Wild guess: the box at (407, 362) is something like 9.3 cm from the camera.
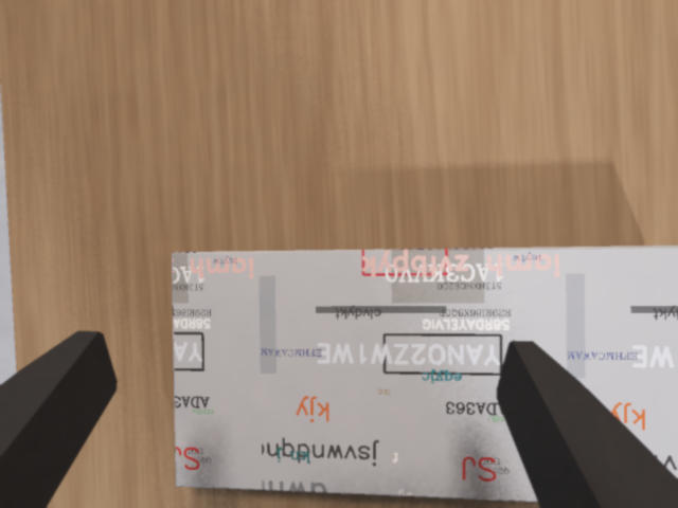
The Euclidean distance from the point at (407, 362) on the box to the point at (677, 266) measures 9 cm.
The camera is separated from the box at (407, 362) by 14.7 cm.
